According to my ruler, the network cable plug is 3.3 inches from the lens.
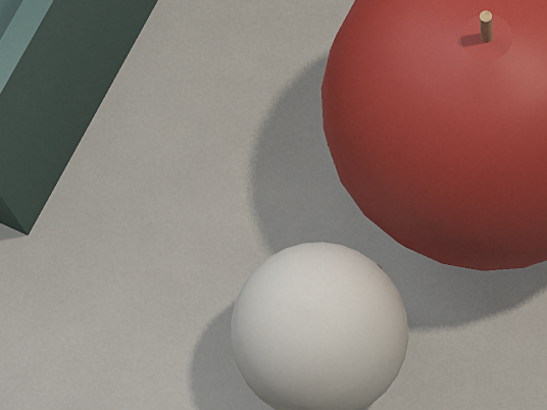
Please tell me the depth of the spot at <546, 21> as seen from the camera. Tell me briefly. Estimated at 16.6 inches.
